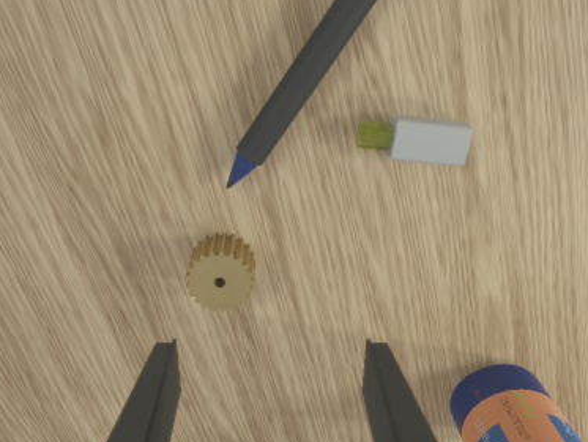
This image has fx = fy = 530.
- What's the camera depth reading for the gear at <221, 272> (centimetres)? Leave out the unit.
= 25
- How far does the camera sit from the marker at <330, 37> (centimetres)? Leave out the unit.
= 21.8
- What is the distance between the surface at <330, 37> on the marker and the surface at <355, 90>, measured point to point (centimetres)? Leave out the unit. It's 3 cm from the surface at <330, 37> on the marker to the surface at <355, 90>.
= 3
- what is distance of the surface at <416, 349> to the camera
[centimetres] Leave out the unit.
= 28.5
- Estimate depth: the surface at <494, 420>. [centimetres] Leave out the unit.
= 25.7
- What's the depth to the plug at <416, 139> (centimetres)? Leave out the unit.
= 22.4
